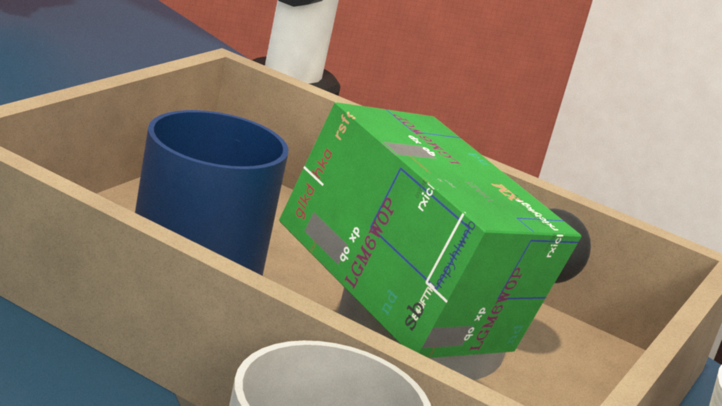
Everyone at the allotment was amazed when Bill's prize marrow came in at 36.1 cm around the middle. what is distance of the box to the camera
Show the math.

Actual size ≈ 13.9 cm
Opposite edges: (313, 147), (531, 322)
Size in pixels = sqrt((531 - 313)^2 + (322 - 147)^2) = 280 px
Focal length ≈ 1200 px
Depth = focal length * actual size / size in pixels = 1200 * 13.9 / 280 = 59.6 cm
